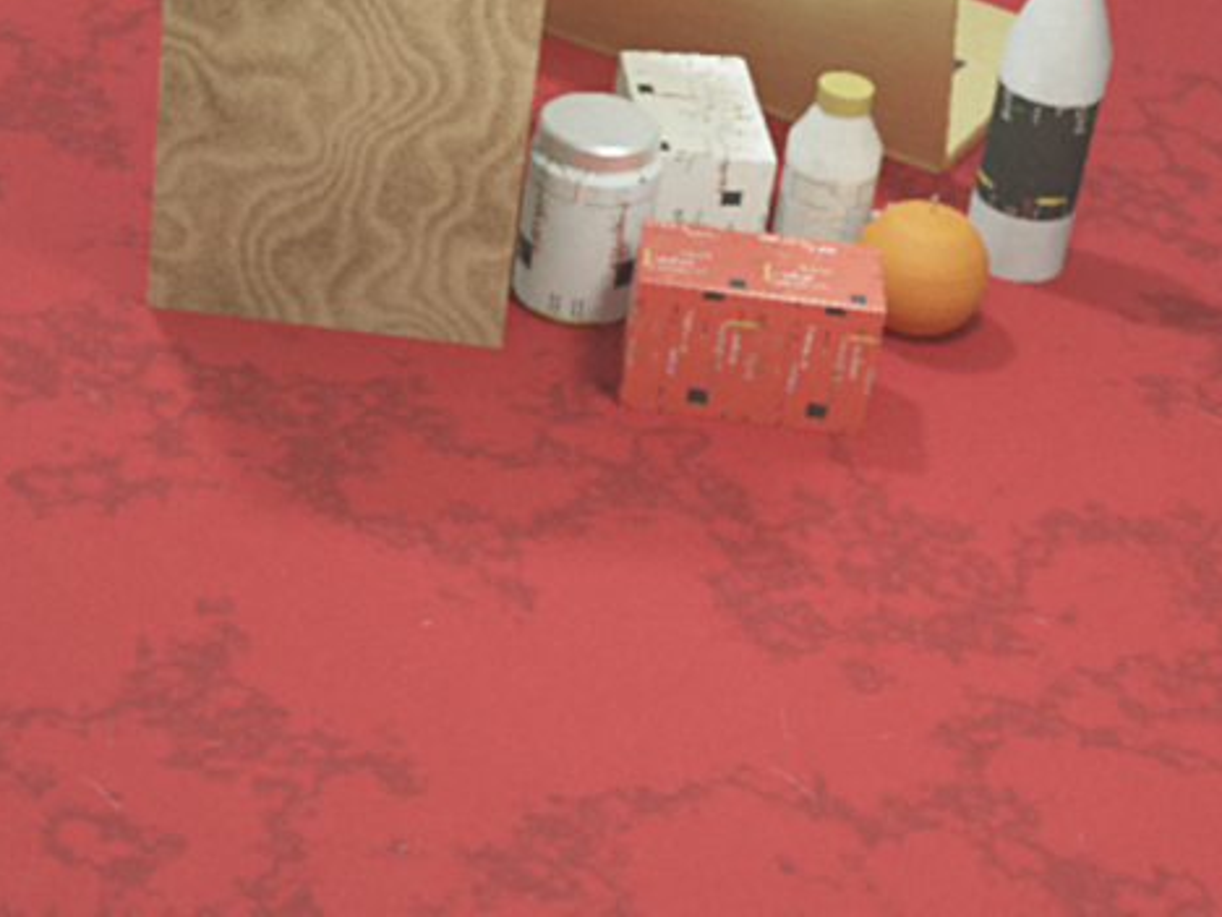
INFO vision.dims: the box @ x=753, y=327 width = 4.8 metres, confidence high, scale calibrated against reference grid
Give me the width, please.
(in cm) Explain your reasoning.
4.8 metres can't be right, so I'll go by the picture.
Depth ≈ 150.2 cm
Edges: (627, 312), (878, 344)
Size in pixels = √((878 - 627)² + (344 - 312)²) = 253 px
Focal length ≈ 2930 px
Real size = depth × size in pixels / focal length = 150.2 × 253 / 2930 = 13.0 cm
